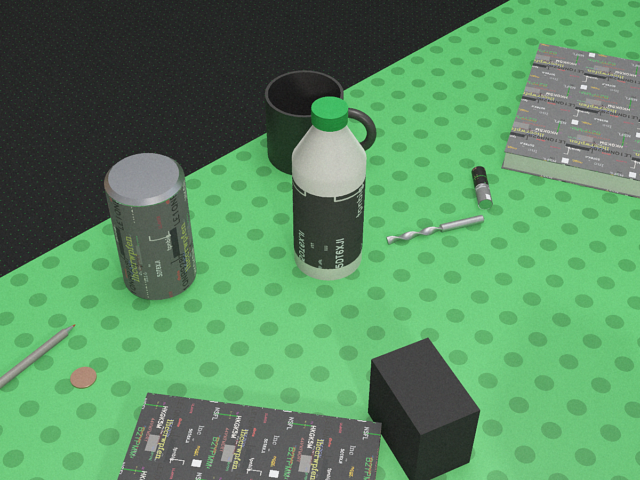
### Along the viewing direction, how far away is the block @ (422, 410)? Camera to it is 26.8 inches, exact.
26.8 inches

